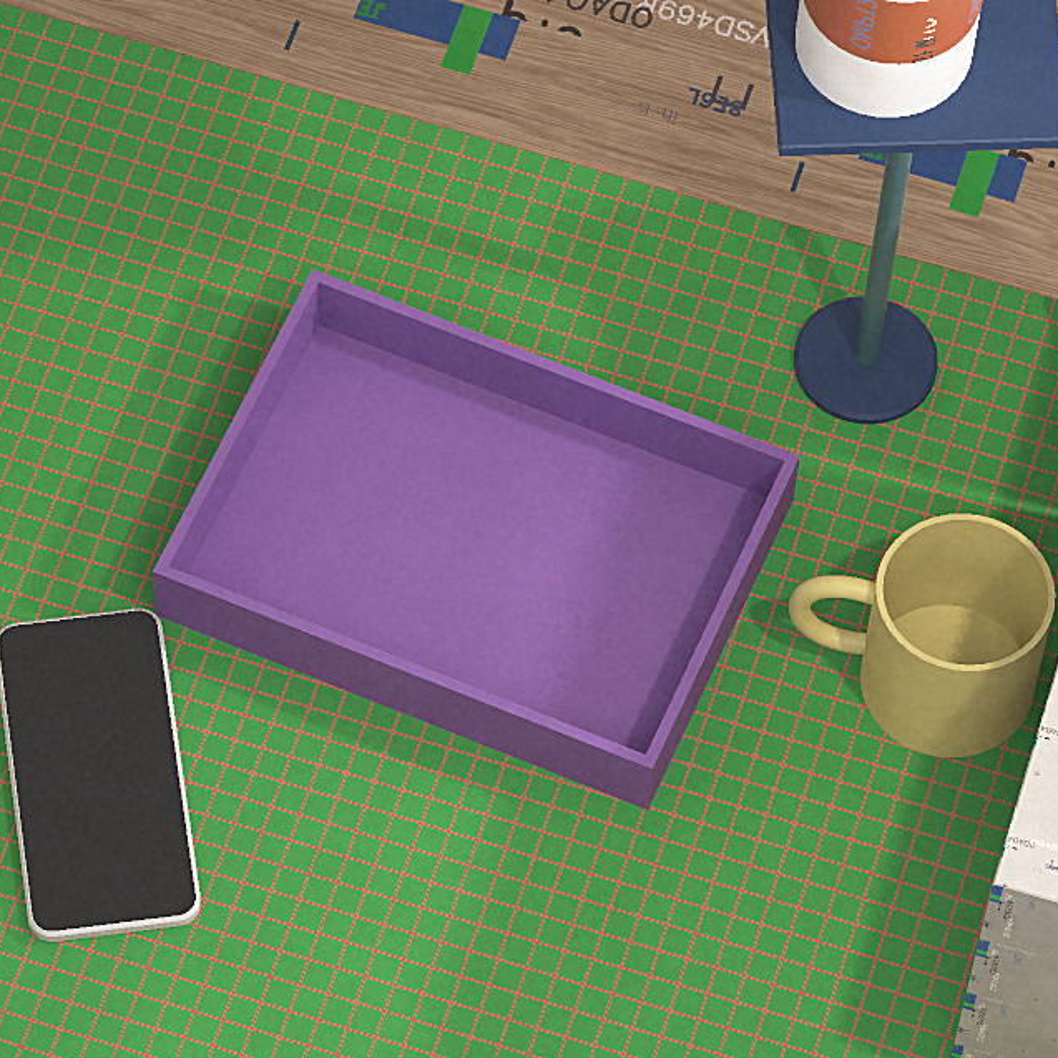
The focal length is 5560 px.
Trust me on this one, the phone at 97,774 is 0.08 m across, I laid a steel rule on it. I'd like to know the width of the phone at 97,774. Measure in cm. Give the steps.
Real size = 8.0 cm (your figure)
No estimate is needed, so the answer is 8.0 cm.
